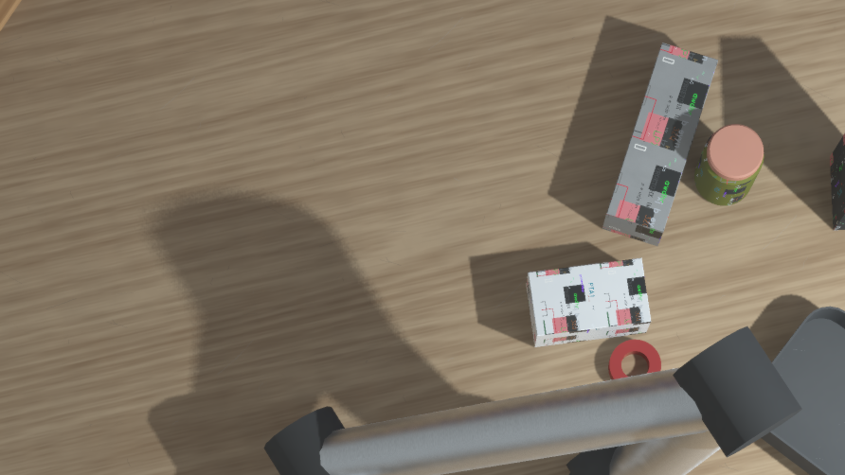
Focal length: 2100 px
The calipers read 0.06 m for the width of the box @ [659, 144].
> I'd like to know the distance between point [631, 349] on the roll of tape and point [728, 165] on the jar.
I get 0.21 m.
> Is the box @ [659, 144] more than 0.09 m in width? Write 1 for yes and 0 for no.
0
